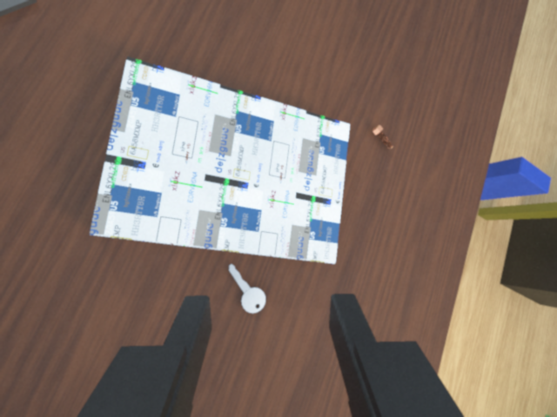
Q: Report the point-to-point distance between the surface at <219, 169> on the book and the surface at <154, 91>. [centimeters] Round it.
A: 7 centimeters
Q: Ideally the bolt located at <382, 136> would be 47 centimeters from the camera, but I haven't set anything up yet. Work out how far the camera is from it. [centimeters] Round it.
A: 31 centimeters
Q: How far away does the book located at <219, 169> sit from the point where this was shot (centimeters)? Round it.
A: 23 centimeters
